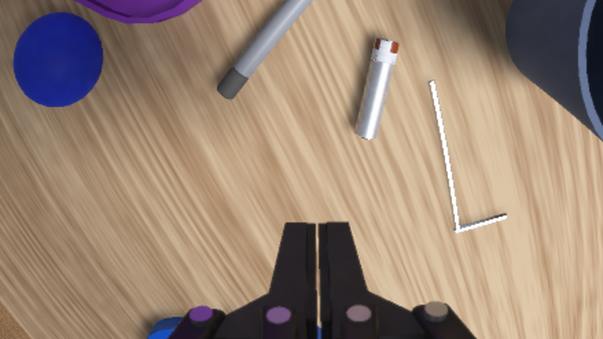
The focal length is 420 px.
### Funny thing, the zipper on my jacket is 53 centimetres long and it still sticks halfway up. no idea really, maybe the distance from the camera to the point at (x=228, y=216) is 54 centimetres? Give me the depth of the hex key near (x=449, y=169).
Approximately 19.3 centimetres

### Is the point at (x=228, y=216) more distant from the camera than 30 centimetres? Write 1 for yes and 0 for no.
0

